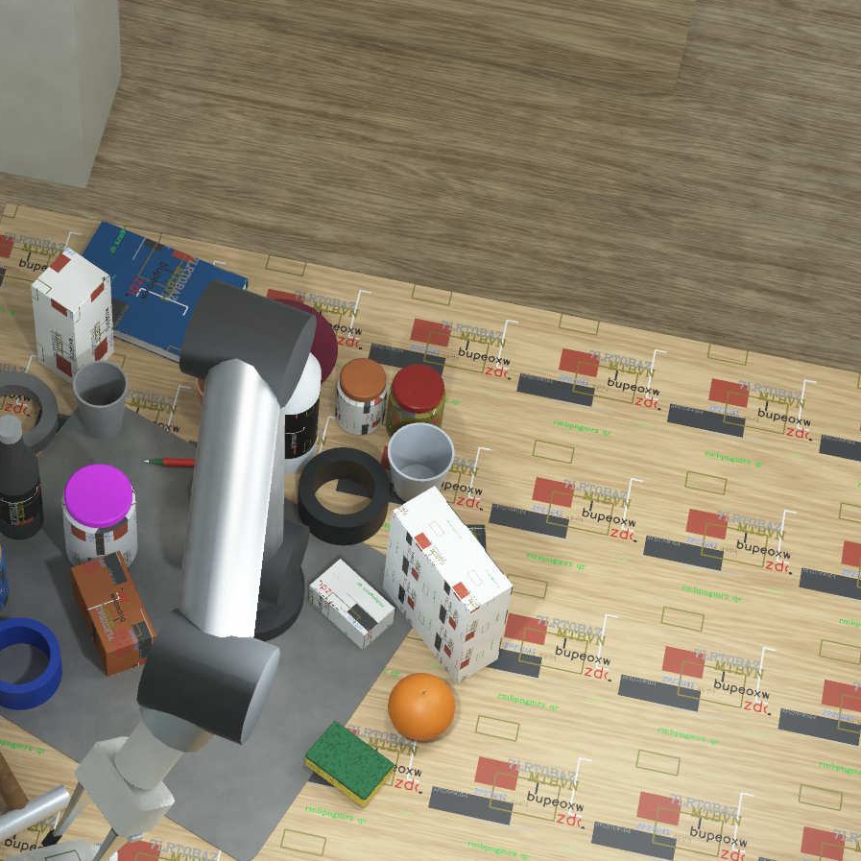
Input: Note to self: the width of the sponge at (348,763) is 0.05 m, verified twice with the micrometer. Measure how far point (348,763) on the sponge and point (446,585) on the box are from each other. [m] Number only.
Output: 0.2
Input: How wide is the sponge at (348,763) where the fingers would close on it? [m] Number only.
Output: 0.05
